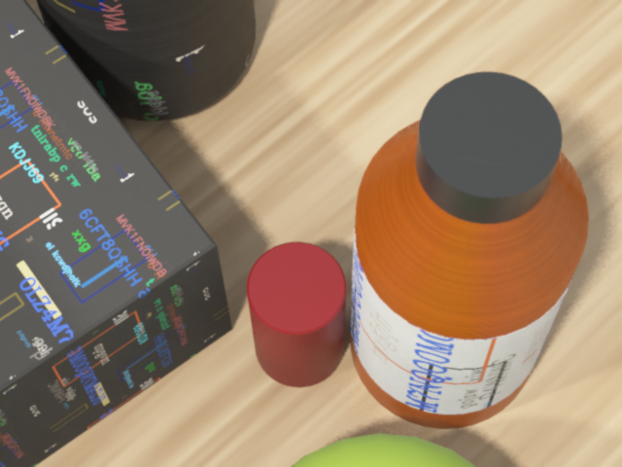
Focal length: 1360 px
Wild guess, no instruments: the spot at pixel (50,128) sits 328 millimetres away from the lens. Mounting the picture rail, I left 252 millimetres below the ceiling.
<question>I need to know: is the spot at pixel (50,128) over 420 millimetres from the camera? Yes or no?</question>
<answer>No</answer>
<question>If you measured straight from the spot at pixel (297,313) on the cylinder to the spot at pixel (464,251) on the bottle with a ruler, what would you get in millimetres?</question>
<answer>My estimate is 71 millimetres.</answer>
